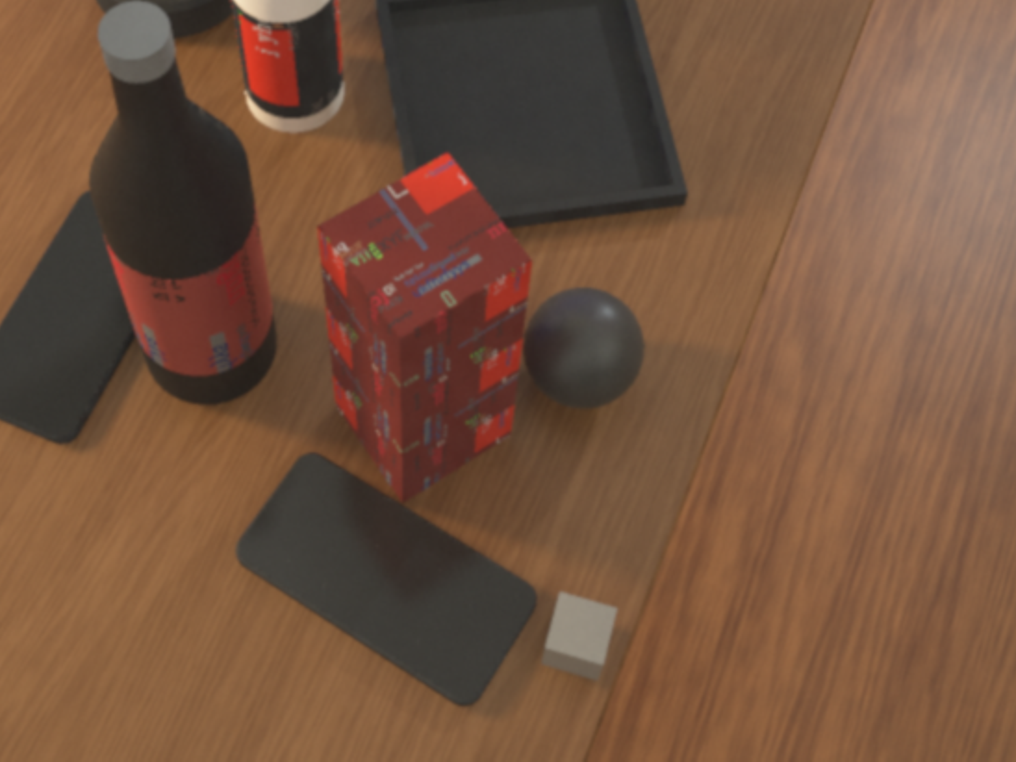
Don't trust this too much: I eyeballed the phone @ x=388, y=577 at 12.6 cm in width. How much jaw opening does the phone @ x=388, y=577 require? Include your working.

Depth: about 88.0 cm
Edge pixels: (348, 635), (424, 518)
Size in pixels = sqrt((424 - 348)^2 + (635 - 518)^2) = 140 px
Focal length: about 1680 px
True size = depth * size in pixels / focal length = 88.0 * 140 / 1680 = 7.3 cm
